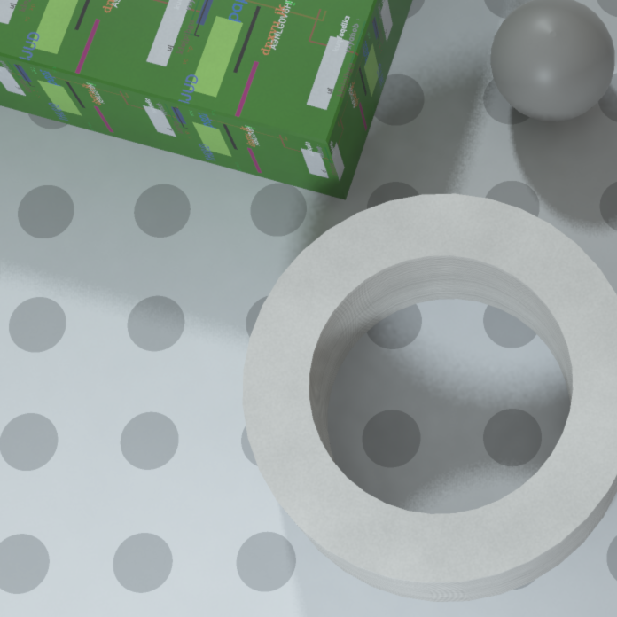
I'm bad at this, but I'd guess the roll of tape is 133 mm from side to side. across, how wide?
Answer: around 113 mm
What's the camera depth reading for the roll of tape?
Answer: around 565 mm
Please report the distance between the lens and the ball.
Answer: around 583 mm
